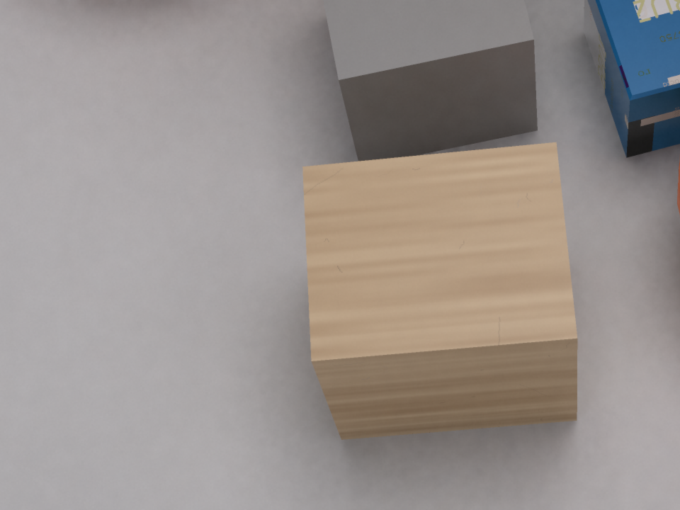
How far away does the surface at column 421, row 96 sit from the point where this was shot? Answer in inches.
Approximately 17.9 inches

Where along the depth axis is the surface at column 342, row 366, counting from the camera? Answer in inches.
Approximately 16 inches

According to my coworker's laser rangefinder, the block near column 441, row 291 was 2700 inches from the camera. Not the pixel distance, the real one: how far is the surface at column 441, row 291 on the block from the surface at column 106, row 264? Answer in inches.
Approximately 4.5 inches

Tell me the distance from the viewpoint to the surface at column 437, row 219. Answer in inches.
Approximately 16.2 inches

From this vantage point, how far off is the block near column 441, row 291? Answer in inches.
Roughly 15.9 inches. The 2700 inches figure must have the wrong number or unit.

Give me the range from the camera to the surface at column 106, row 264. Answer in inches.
Approximately 18.9 inches

